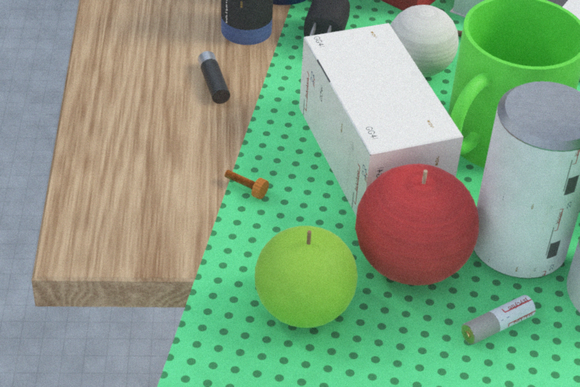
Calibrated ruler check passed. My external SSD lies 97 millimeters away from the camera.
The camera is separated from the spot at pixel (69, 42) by 2483 millimeters.
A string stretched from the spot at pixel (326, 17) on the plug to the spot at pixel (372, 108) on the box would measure 167 millimeters.
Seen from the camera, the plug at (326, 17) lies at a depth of 970 millimeters.
